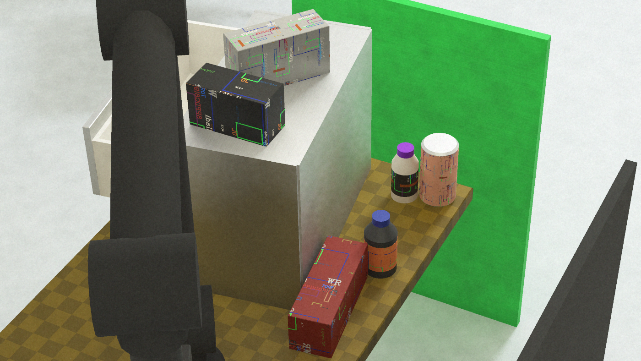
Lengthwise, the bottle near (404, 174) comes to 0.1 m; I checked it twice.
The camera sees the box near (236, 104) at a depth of 1.7 m.
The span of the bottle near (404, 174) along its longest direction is 0.1 m.
